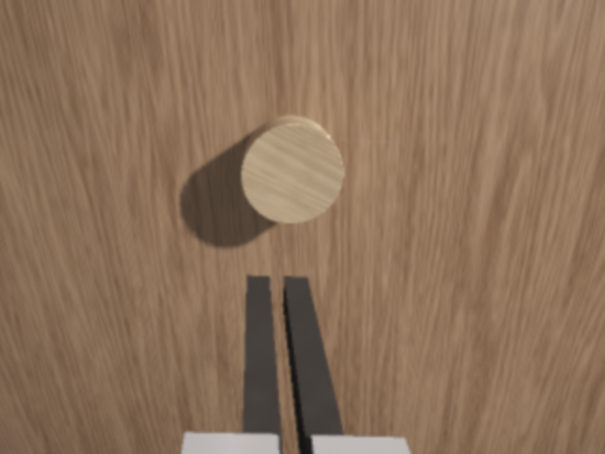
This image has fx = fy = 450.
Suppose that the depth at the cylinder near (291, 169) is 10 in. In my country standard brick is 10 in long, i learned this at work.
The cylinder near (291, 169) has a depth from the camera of 10 in.
